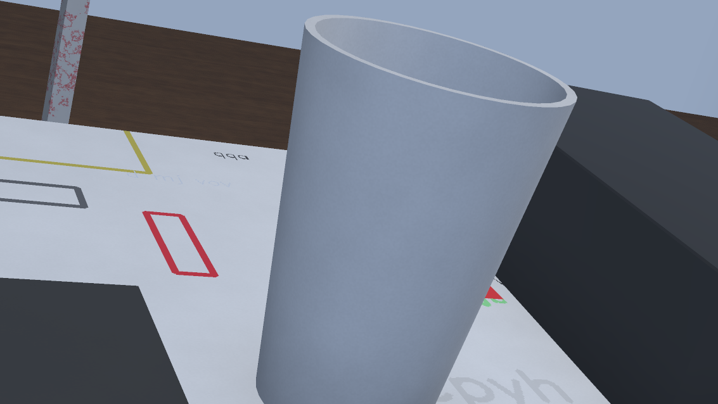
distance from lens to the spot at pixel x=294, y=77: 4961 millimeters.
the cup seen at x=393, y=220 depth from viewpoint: 316 millimeters
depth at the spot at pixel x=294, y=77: 4961 millimeters
